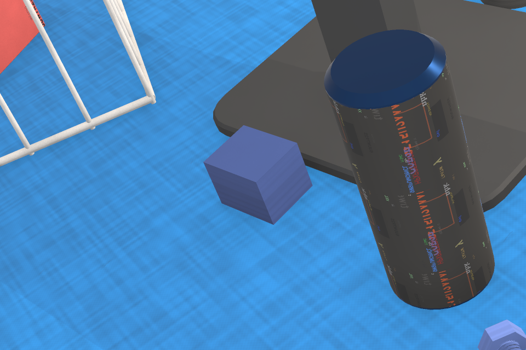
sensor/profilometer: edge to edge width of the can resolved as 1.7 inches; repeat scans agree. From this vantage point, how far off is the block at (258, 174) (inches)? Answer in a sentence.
It's 18.7 inches away.

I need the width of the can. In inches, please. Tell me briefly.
According to the information above, 1.7 inches.

